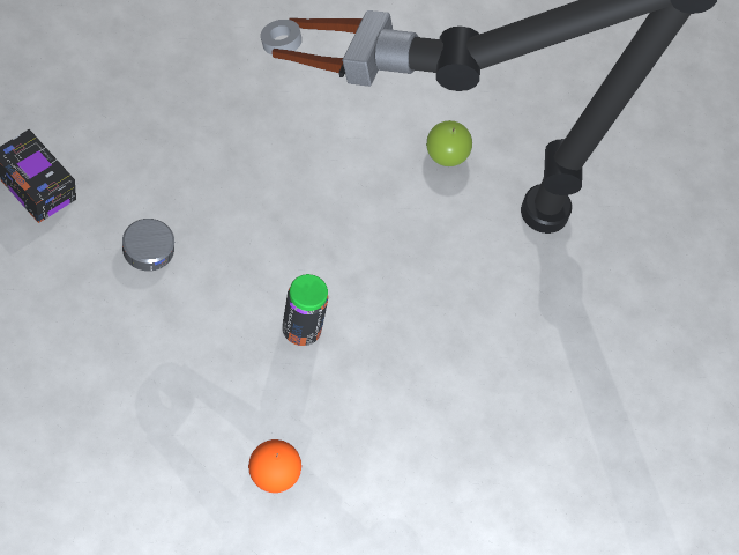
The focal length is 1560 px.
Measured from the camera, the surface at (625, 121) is 2.8m away.
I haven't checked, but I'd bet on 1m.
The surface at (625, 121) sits 2.8m from the camera.
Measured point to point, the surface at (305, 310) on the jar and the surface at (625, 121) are 0.8m apart.
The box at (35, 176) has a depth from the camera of 2.6m.
